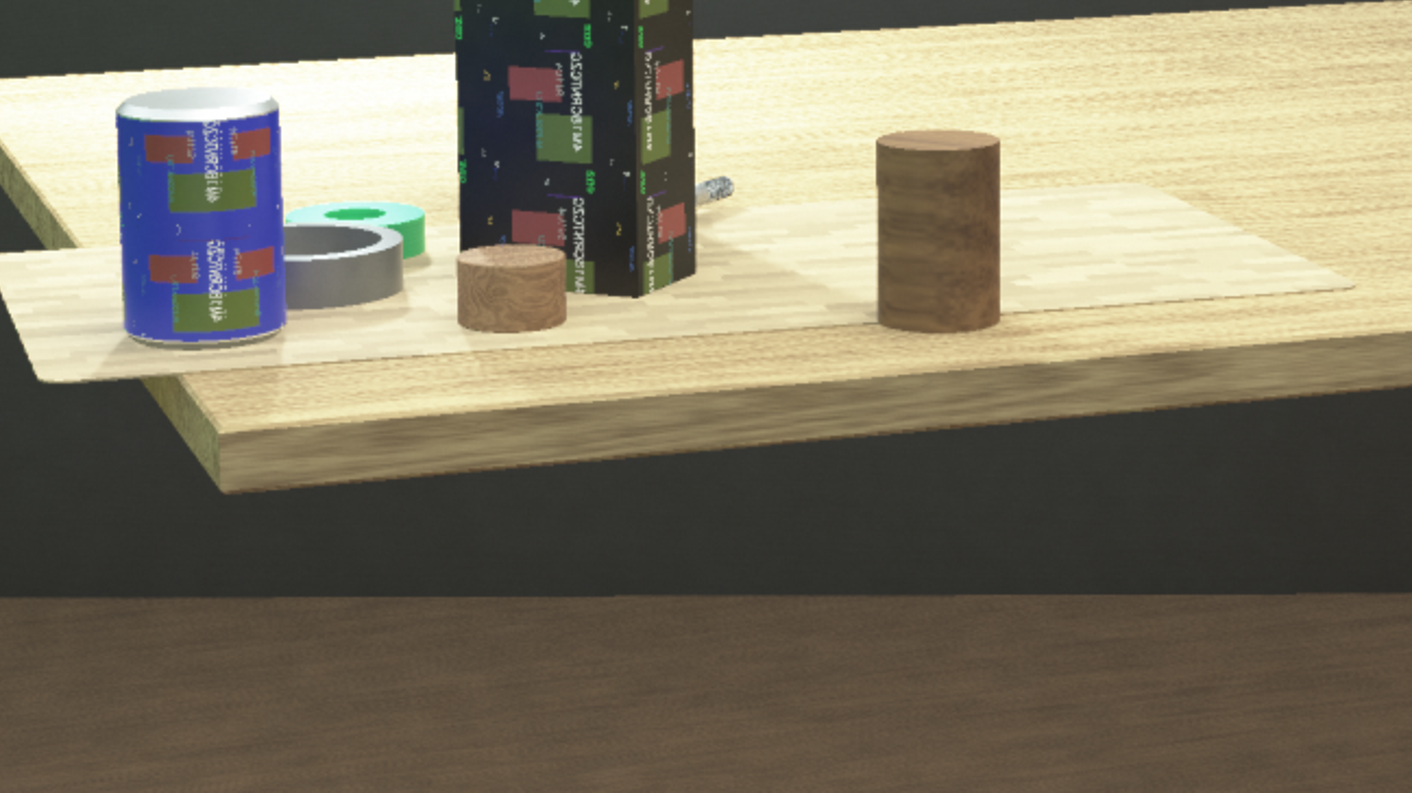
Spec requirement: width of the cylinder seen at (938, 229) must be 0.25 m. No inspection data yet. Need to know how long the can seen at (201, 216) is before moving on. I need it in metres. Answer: 0.12
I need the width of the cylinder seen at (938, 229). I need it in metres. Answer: 0.06
